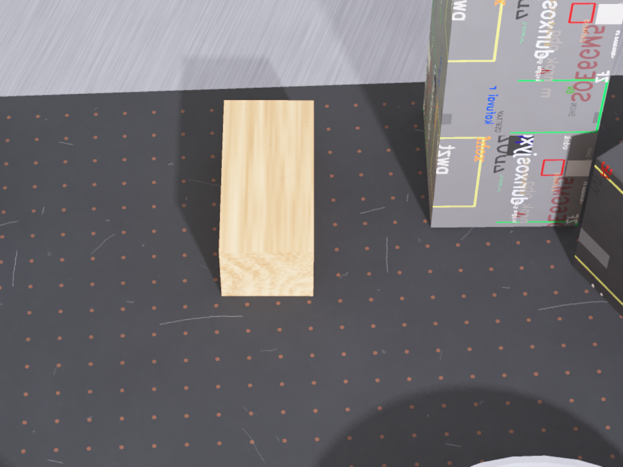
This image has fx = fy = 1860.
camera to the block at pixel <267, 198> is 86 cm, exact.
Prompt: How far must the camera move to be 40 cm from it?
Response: 46 cm

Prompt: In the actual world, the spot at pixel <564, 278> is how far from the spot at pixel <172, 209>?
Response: approximately 19.1 cm

